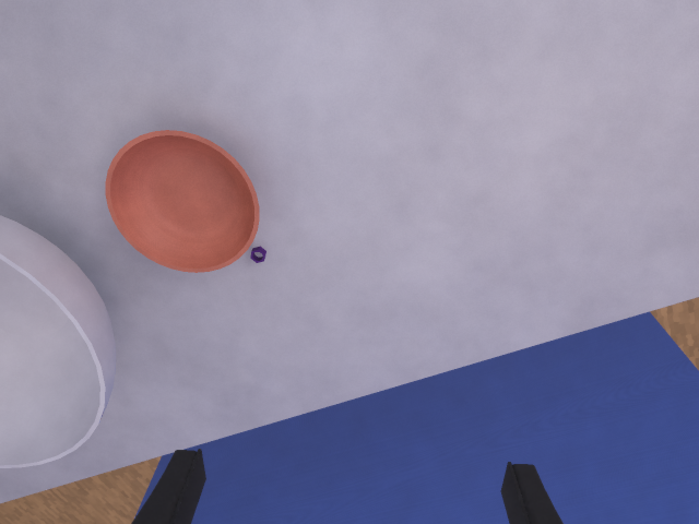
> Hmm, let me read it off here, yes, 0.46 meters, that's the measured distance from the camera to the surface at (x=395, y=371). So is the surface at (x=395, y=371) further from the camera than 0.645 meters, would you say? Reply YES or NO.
NO
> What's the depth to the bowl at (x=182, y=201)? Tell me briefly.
0.377 meters from the camera.
